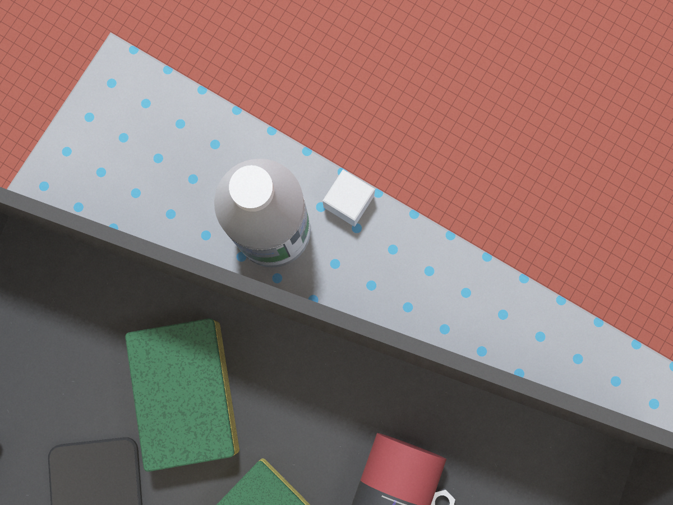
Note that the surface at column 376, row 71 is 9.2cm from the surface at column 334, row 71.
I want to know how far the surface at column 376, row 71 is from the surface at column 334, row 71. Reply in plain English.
The segment joining the surface at column 376, row 71 and the surface at column 334, row 71 has a length of 9.2cm.
